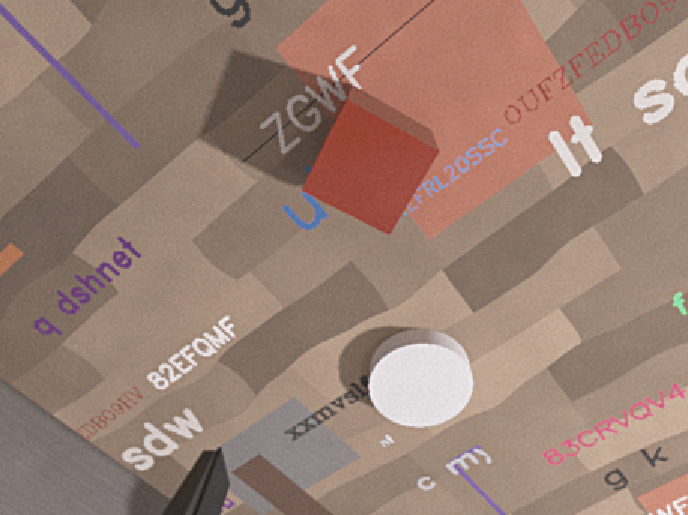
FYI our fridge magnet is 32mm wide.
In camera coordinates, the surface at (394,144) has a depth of 181mm.
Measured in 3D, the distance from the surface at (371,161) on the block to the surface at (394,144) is 9mm.
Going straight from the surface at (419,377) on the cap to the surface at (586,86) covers 139mm.
